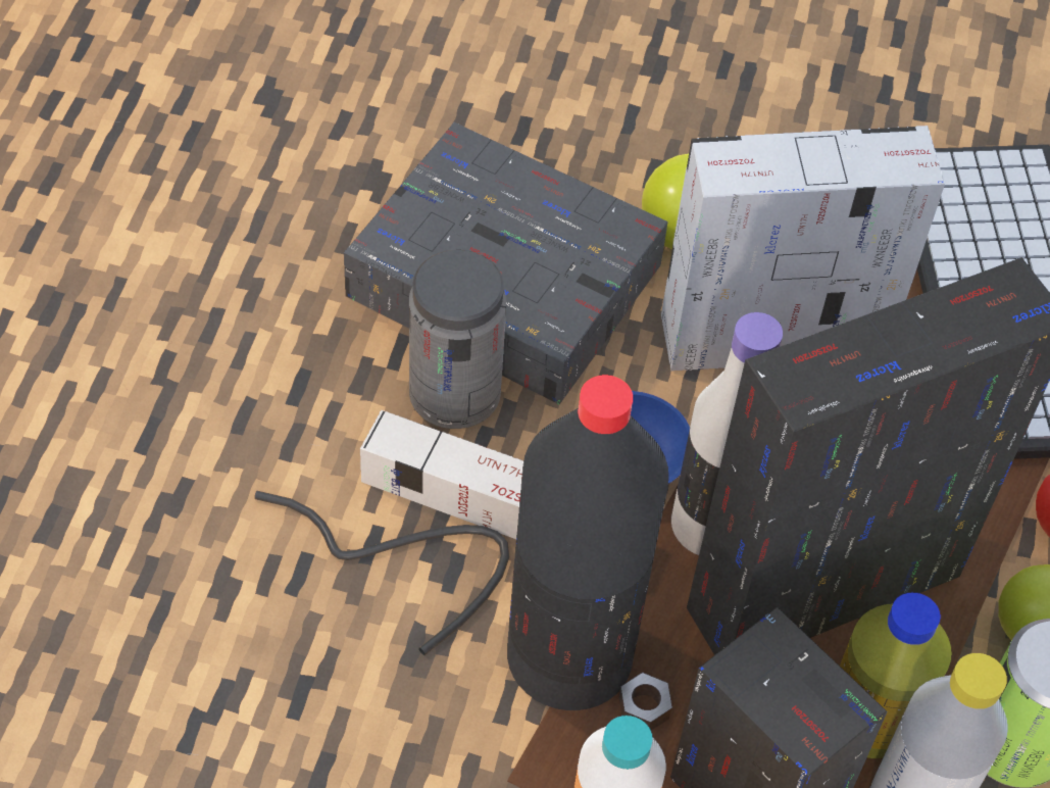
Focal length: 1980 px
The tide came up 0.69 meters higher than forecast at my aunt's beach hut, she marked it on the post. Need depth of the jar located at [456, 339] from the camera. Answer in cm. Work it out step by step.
Actual size: about 6.7 cm
Endpoints: (409, 339), (503, 339)
Size in pixels = 503 - 409 = 94 px
Depth = focal length * actual size / size in pixels = 1980 * 6.7 / 94 = 141.1 cm
